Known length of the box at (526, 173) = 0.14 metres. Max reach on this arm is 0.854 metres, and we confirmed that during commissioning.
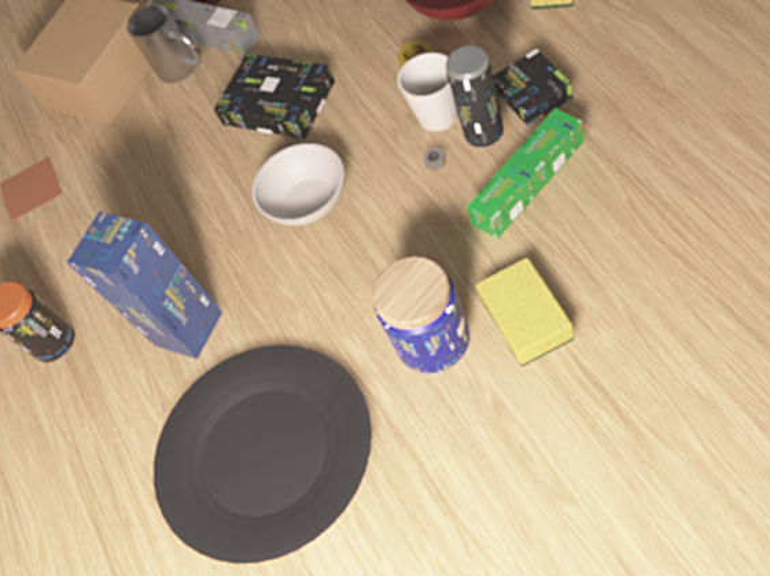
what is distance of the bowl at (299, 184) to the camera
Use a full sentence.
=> The distance between the lens and the bowl at (299, 184) is 0.924 metres.
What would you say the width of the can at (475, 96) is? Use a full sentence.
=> The can at (475, 96) measures 0.038 metres across.
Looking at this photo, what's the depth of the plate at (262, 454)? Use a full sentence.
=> The camera sees the plate at (262, 454) at a depth of 0.787 metres.
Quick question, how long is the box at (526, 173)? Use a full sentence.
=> The longest visible dimension of the box at (526, 173) is 0.14 metres.
